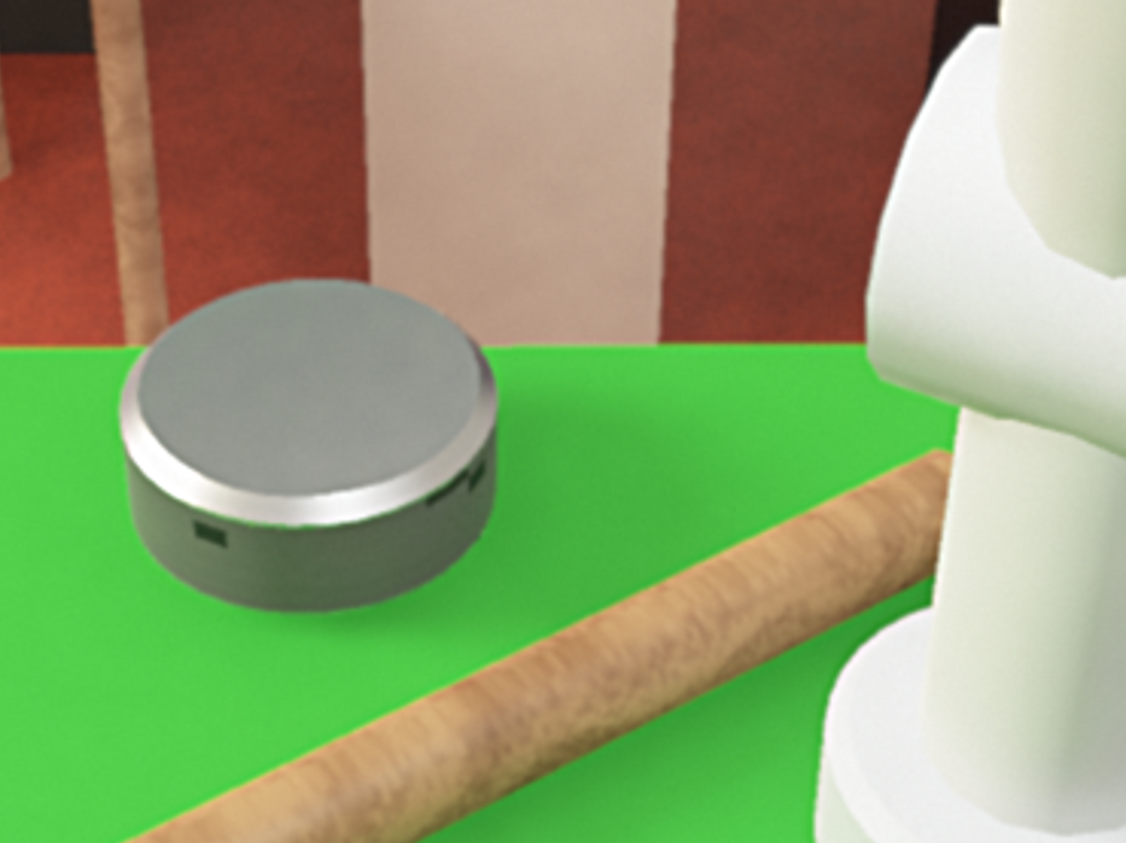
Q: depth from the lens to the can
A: Looks like 20.9 inches.
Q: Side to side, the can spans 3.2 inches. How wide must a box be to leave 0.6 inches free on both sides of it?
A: That comes to 4.4 inches.
